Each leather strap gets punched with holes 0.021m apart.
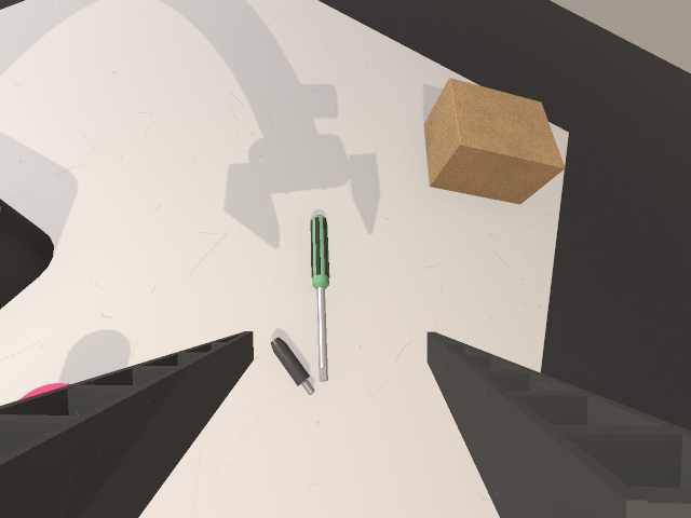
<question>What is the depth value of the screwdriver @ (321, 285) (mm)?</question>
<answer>258 mm</answer>
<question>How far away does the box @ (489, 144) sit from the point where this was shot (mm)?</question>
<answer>306 mm</answer>
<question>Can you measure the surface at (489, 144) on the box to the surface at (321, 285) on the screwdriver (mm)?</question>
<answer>226 mm</answer>
